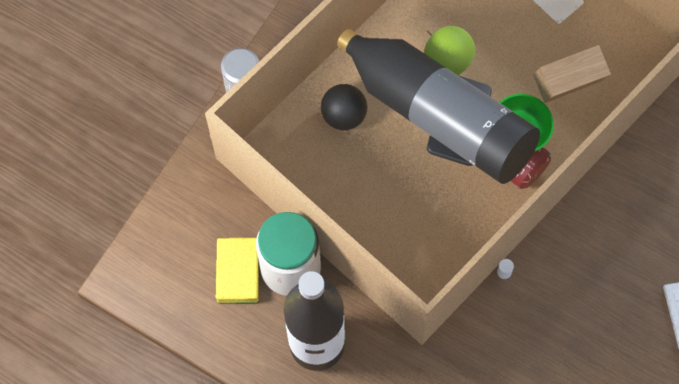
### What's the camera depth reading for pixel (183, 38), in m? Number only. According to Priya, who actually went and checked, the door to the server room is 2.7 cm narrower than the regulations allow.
3

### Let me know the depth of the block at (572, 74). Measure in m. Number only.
2.03

